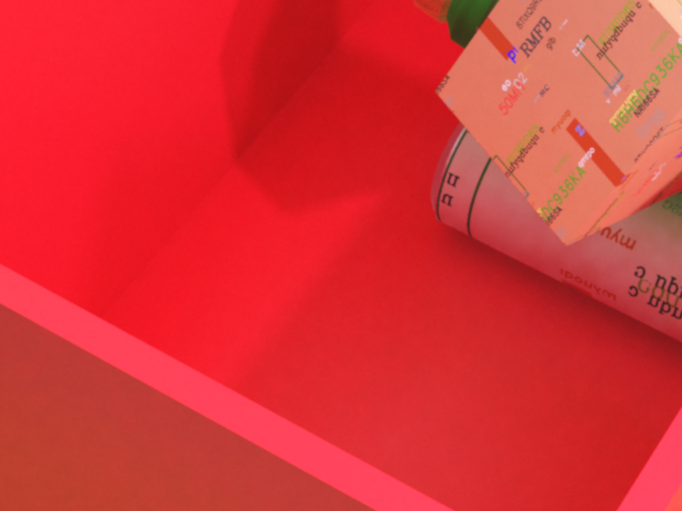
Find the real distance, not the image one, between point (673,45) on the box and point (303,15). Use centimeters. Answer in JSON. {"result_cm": 29}
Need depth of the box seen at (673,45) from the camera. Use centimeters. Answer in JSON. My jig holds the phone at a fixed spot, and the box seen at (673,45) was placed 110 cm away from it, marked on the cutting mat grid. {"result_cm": 110}
